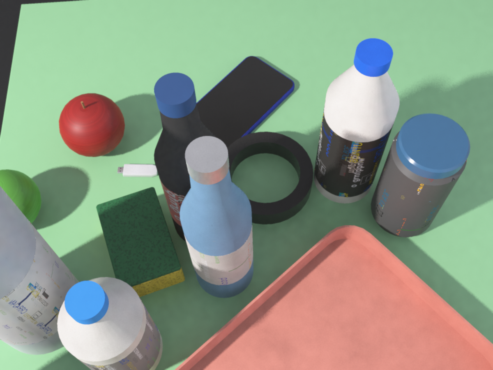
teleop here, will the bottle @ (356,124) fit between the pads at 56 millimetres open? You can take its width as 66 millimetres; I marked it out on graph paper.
no
